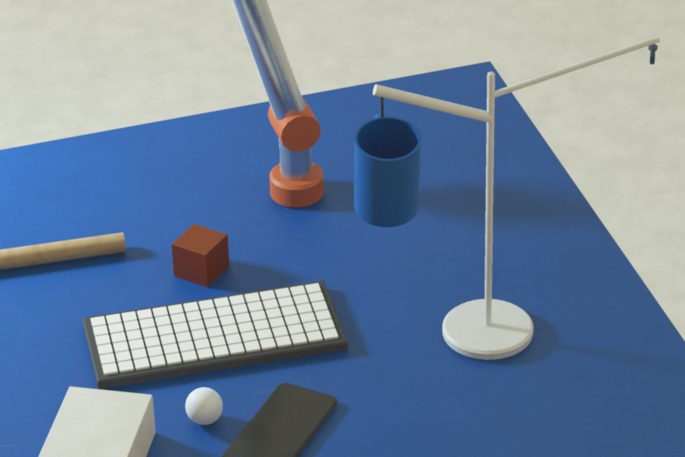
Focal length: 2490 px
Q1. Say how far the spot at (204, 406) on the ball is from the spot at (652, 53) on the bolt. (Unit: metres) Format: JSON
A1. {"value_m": 0.65}

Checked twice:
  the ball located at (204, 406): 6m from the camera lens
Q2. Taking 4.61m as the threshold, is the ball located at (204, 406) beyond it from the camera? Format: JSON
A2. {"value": true}

